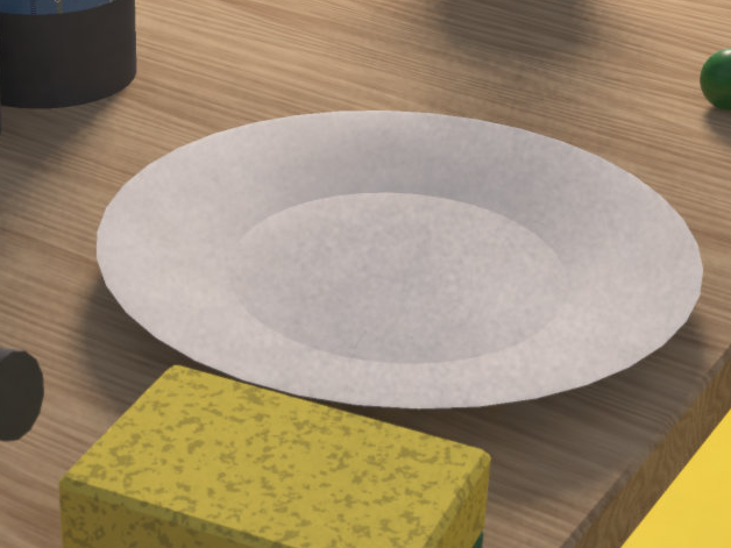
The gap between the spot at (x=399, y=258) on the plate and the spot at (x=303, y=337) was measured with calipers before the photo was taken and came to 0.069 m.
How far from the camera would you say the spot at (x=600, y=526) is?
Around 0.572 m
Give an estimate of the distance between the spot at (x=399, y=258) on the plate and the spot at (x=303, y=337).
0.069 m
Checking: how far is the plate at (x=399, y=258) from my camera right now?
Around 0.69 m
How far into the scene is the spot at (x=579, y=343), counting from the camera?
Around 0.627 m
